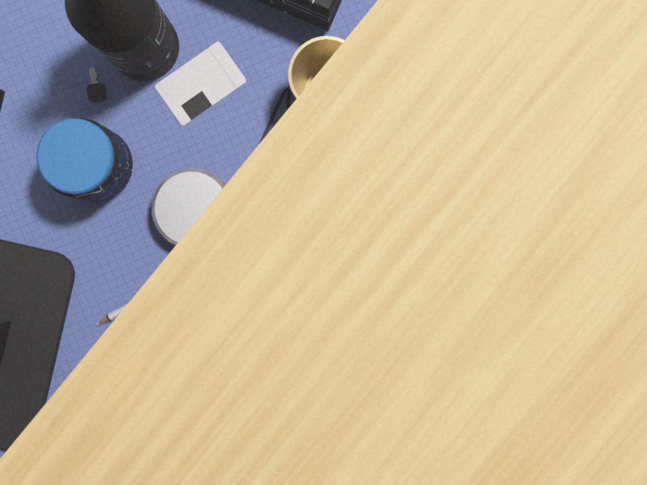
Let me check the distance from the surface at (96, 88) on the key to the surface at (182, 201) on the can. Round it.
approx. 16 cm
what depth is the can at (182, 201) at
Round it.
approx. 103 cm
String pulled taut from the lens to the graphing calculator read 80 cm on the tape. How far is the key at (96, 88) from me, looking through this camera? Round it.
approx. 107 cm
